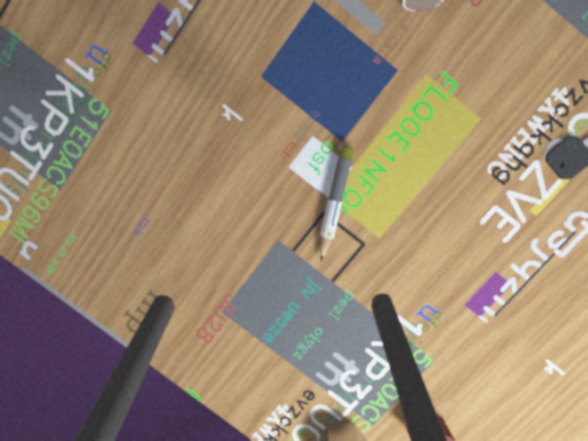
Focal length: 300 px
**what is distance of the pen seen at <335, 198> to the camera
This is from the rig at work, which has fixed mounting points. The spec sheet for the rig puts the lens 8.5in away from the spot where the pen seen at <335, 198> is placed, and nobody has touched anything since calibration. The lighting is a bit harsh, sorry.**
The pen seen at <335, 198> has a depth from the camera of 8.5in.

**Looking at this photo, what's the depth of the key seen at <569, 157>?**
The distance between the lens and the key seen at <569, 157> is 8.3in.

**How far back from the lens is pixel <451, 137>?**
Pixel <451, 137> is at a depth of 8.5in.

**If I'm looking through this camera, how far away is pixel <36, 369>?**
Measured from the camera, pixel <36, 369> is 43.2in away.

